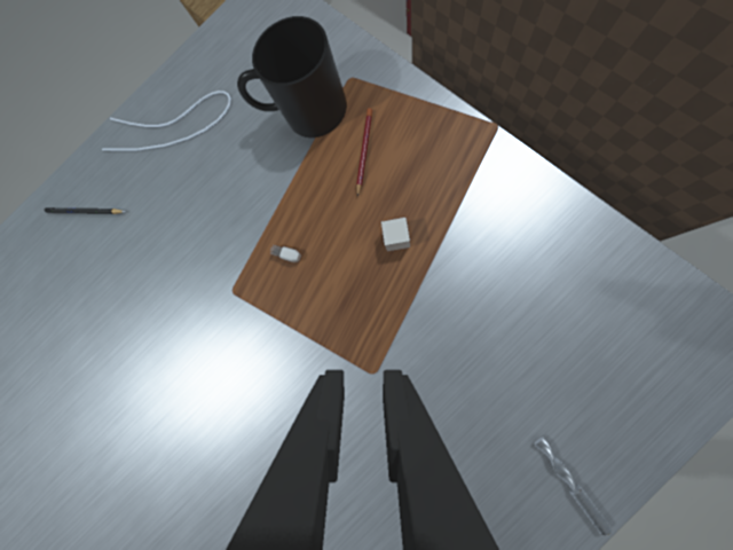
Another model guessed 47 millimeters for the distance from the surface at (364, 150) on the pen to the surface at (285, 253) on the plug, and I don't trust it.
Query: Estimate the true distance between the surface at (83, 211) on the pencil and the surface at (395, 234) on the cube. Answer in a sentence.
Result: As the crow flies, the surface at (83, 211) on the pencil to the surface at (395, 234) on the cube is 462 millimeters.
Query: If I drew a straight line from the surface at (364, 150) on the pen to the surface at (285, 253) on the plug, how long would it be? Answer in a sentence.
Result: The distance from the surface at (364, 150) on the pen to the surface at (285, 253) on the plug is 162 millimeters.
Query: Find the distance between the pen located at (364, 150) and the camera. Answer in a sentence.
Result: The distance between the lens and the pen located at (364, 150) is 363 millimeters.
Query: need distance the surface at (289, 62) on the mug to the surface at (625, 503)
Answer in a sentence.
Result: A straight line from the surface at (289, 62) on the mug to the surface at (625, 503) would be 592 millimeters long.
